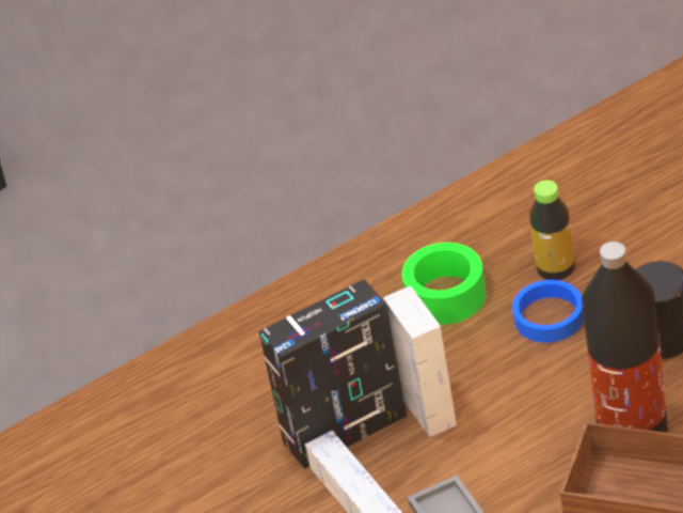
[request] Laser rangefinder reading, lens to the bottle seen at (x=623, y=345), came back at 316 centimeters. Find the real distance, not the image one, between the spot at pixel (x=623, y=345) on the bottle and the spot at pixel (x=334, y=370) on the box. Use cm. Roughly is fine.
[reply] 30 centimeters
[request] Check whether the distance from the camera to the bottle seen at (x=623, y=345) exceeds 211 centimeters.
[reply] yep
